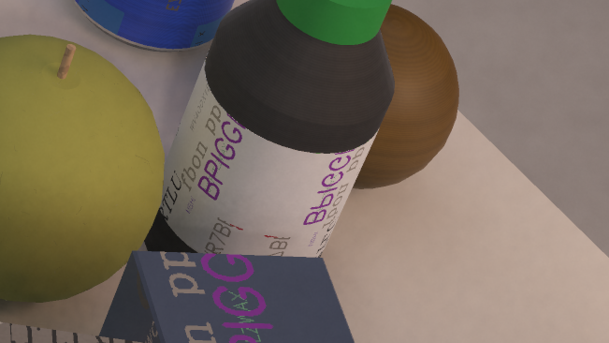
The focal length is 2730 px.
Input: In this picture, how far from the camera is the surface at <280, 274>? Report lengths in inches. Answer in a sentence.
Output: The z-distance from the camera to the surface at <280, 274> is 27.2 inches.
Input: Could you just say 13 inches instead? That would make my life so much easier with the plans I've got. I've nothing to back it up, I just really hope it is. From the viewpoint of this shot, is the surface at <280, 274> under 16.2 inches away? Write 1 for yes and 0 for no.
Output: 0
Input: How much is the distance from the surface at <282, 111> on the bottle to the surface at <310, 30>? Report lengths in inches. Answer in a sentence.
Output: Taking depth into account, the surface at <282, 111> on the bottle and the surface at <310, 30> are 0.9 inches apart.
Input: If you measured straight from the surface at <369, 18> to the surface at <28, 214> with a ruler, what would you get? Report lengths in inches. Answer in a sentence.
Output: Taking depth into account, the surface at <369, 18> and the surface at <28, 214> are 4.1 inches apart.
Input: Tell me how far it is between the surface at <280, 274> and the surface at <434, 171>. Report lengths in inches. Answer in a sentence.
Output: The segment joining the surface at <280, 274> and the surface at <434, 171> has a length of 6.8 inches.
